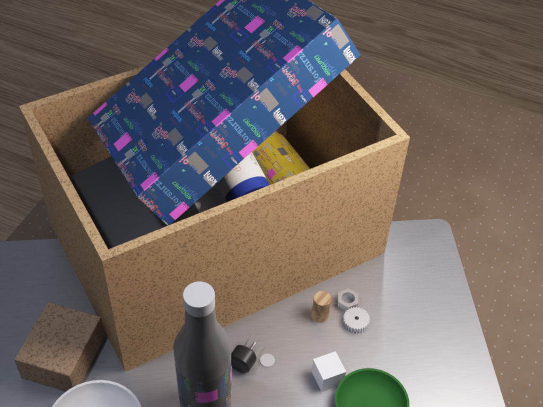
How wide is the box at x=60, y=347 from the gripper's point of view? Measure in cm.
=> 8
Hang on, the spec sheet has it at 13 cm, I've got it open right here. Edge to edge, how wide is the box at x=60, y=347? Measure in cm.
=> 13
